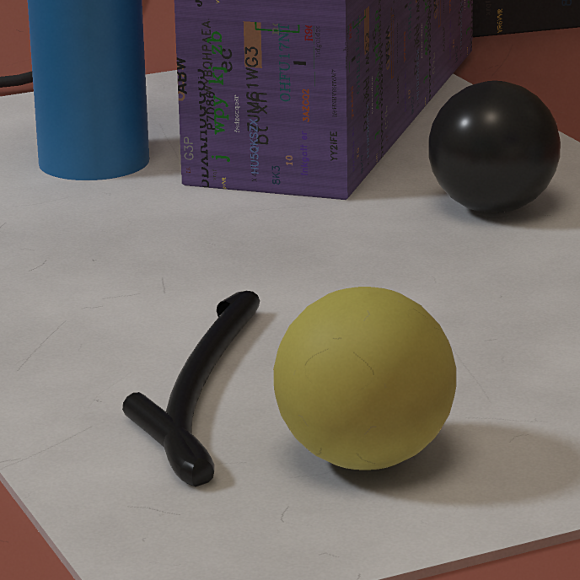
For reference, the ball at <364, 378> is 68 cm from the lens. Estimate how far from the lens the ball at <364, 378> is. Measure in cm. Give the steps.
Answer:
Distance = 68.0 cm (given)
No estimate is needed, so the answer is 68.0 cm.
